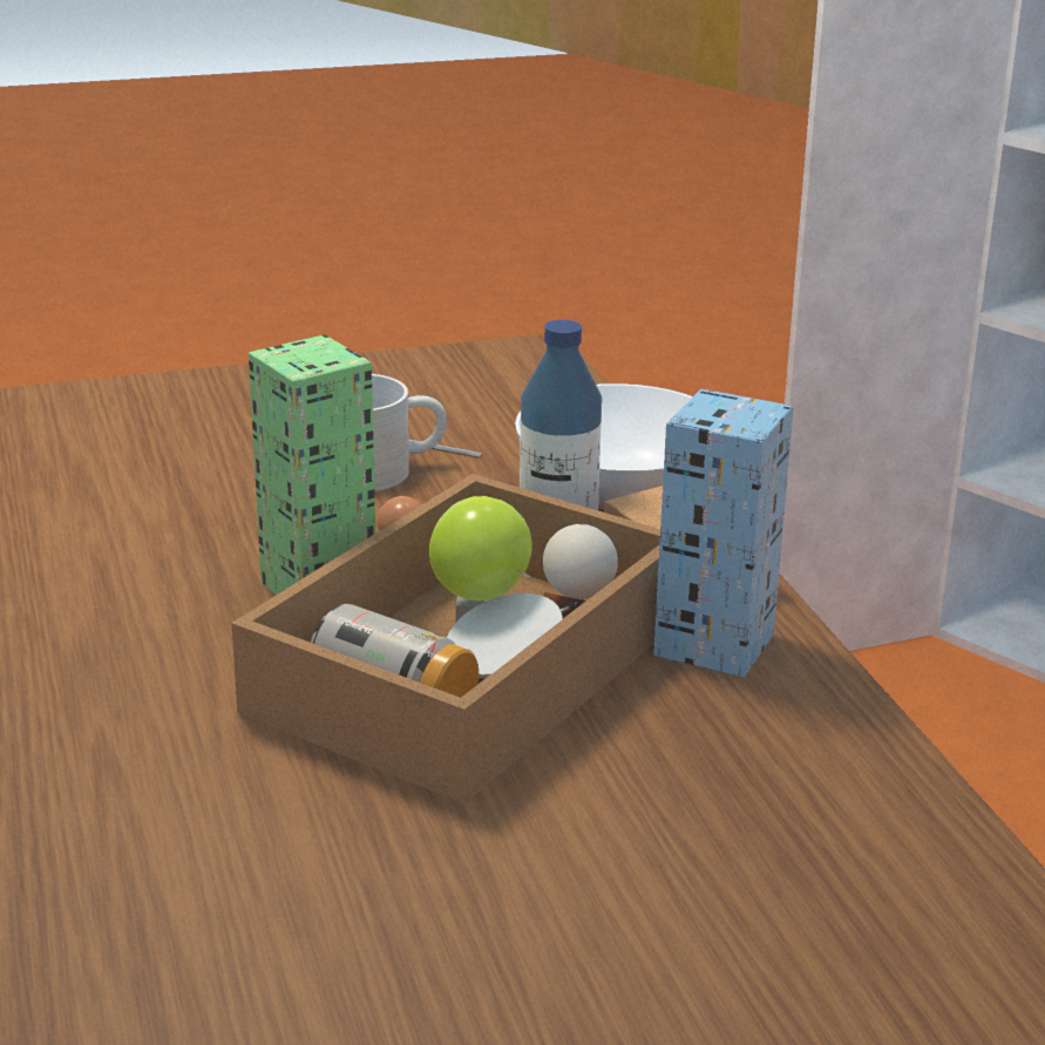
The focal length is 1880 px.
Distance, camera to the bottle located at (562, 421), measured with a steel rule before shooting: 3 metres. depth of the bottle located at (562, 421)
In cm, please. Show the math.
Distance from the camera = 300.0 cm, as given
So the depth is 300.0 cm.
